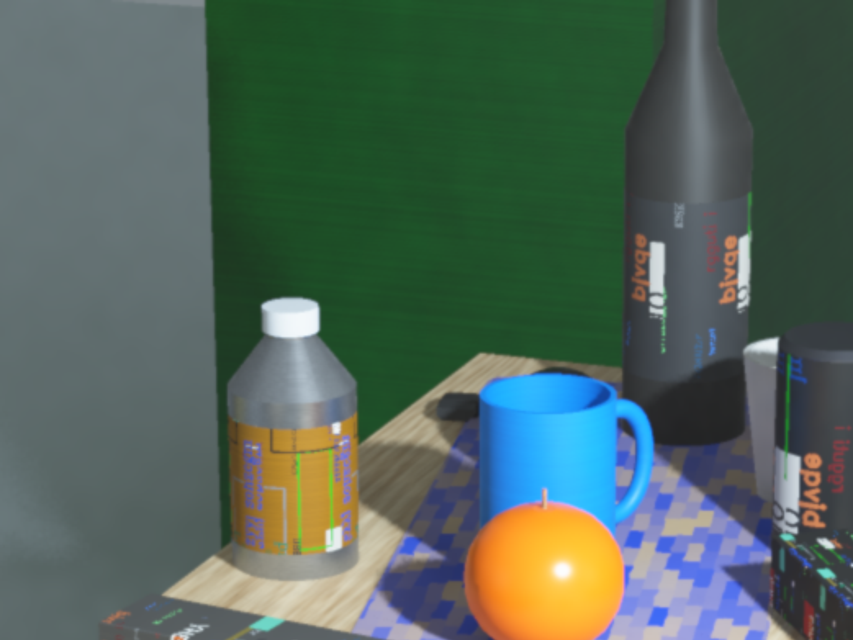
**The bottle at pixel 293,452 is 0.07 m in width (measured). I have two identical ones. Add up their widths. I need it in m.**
It works out to 0.14 meters.

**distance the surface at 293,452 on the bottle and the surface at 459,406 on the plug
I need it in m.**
Straight line: 0.31 meters.

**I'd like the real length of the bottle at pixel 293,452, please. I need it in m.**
0.16 meters end to end.

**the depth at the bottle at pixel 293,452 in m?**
It's 1.94 meters away.

